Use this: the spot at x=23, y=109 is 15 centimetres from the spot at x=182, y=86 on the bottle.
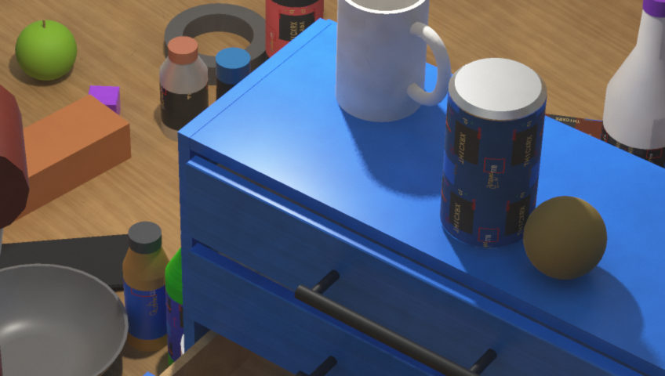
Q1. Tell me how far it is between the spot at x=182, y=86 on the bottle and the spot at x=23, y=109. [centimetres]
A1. 15 centimetres.

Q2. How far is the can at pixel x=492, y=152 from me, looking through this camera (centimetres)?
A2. 122 centimetres.

